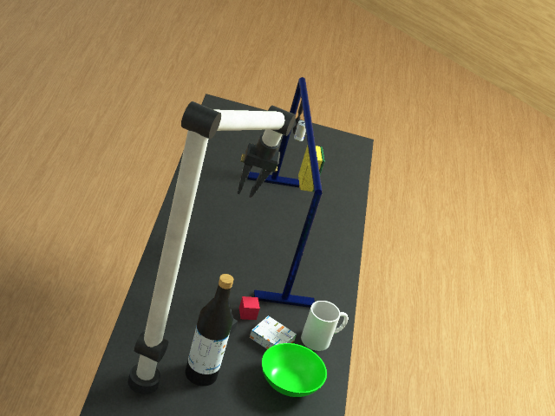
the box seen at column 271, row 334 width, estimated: 0.08 meters.
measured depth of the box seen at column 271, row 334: 2.48 meters.
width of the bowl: 0.15 meters.
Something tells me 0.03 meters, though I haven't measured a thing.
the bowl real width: 0.15 meters.
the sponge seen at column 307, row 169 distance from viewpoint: 2.59 meters.
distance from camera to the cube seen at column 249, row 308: 2.52 meters.
